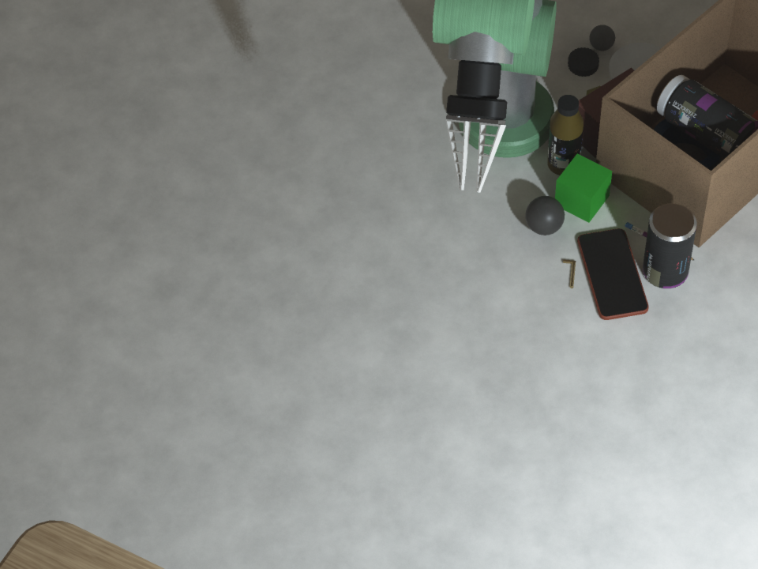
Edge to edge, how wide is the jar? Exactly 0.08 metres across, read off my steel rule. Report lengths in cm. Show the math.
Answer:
Real size ≈ 8.0 cm (your figure)
There's nothing to calculate: the width is 8.0 cm.
